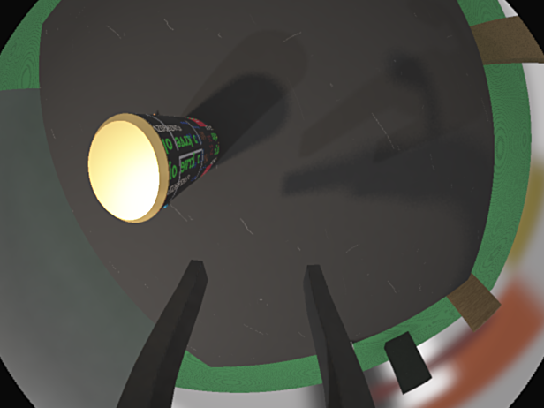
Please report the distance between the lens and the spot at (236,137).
19.5 cm
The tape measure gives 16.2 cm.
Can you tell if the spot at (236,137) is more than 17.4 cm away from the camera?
no
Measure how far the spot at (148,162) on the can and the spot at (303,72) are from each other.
14.5 cm
